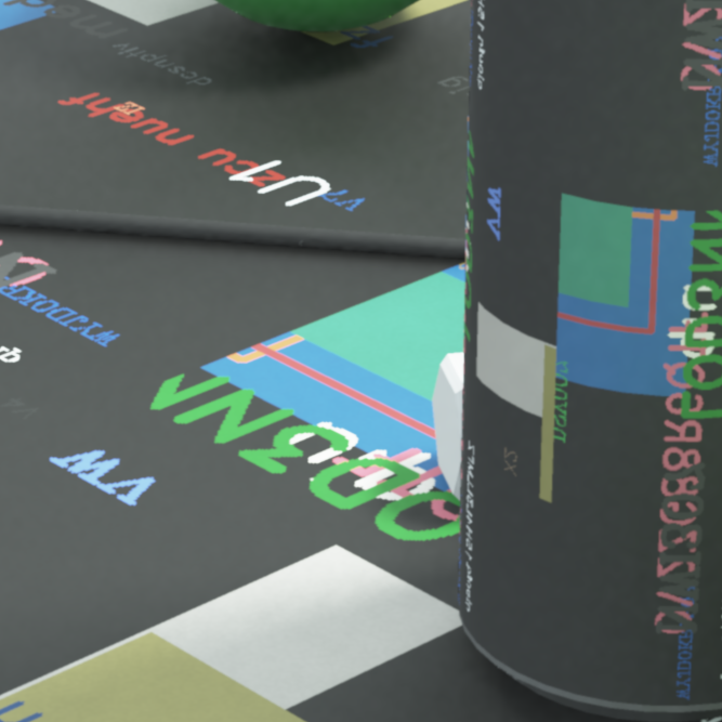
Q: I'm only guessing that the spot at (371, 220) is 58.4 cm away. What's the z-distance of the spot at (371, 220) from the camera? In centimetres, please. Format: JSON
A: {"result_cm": 64.7}
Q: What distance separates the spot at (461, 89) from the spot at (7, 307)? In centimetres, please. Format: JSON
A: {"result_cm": 11.9}
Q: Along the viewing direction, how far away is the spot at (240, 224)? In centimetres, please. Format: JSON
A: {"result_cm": 63.7}
